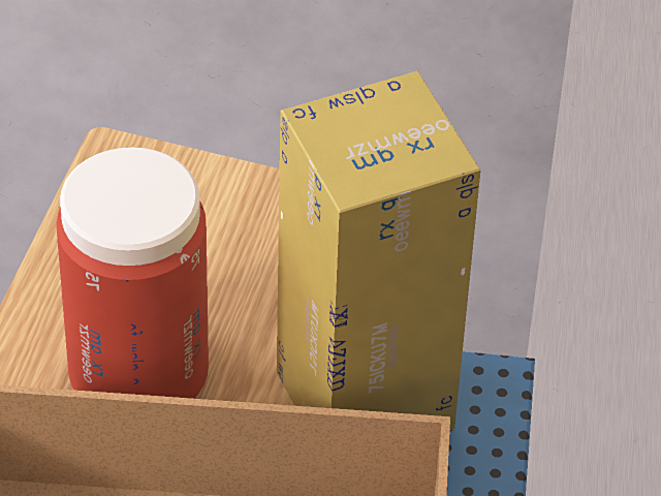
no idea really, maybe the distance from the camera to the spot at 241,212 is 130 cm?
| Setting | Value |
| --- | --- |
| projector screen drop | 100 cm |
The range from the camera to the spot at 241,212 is 141.3 cm.
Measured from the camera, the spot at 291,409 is 123 cm away.
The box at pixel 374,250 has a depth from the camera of 118.2 cm.
